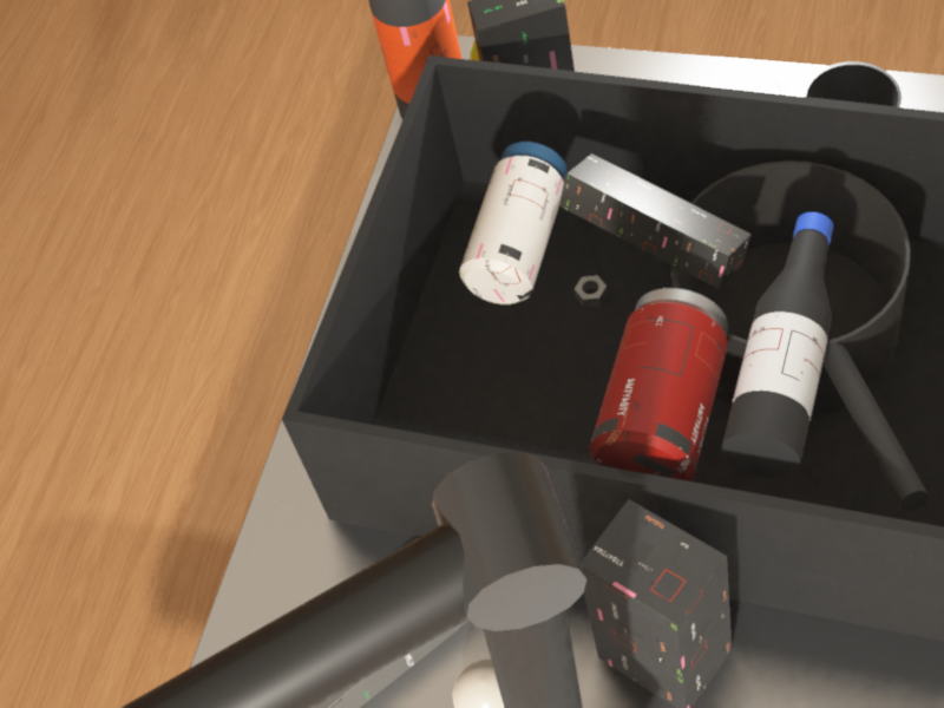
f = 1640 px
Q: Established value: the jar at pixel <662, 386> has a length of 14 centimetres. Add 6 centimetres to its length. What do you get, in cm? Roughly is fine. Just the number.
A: 20
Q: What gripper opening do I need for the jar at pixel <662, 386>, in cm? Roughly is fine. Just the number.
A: 7
